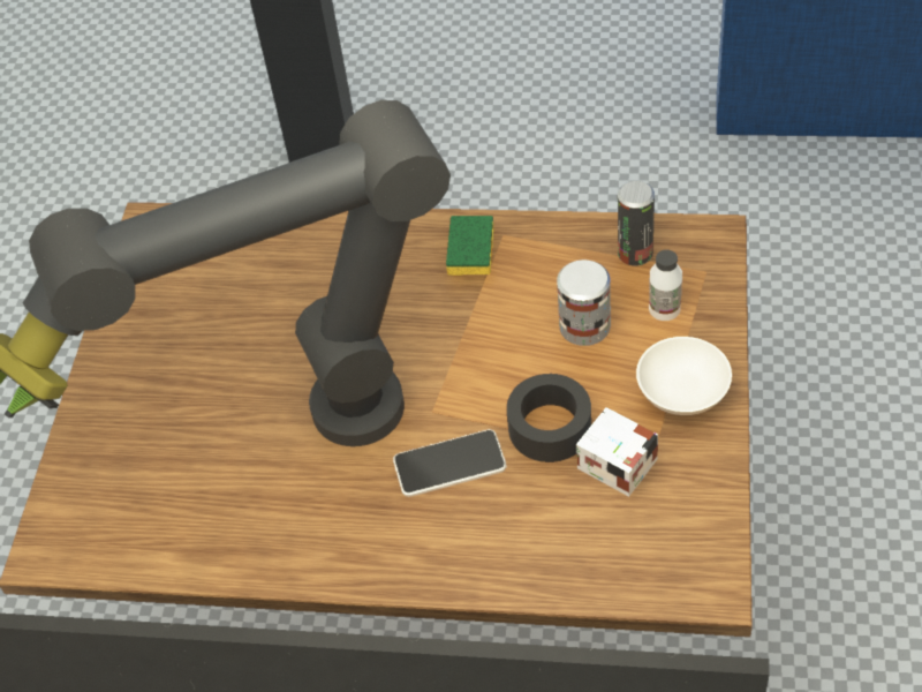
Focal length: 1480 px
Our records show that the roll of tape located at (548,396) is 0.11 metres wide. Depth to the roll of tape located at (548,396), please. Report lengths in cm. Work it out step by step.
Actual span ~ 11.0 cm (as stated)
Endpoints: (507, 418), (590, 418)
Apparent span = 590 - 507 = 83 px
Depth = focal length * actual span / apparent span = 1480 * 11.0 / 83 = 196.1 cm
